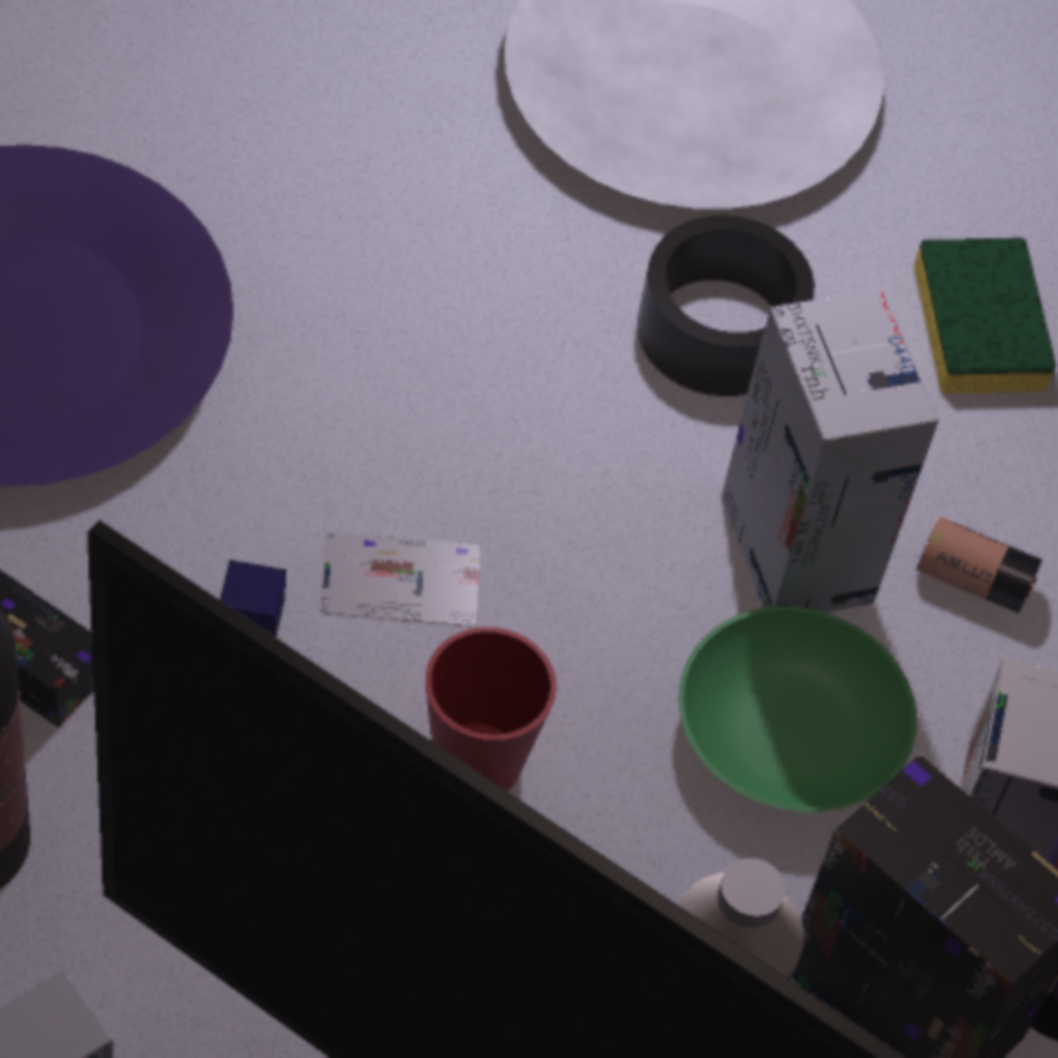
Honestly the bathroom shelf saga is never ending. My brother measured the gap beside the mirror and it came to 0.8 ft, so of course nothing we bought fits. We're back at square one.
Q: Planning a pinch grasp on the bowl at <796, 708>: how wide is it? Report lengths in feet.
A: approximately 0.4 ft
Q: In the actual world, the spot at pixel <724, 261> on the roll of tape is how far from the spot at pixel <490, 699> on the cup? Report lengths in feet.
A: approximately 1.1 ft
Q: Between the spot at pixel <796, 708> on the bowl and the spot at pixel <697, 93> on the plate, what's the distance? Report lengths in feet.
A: approximately 1.5 ft
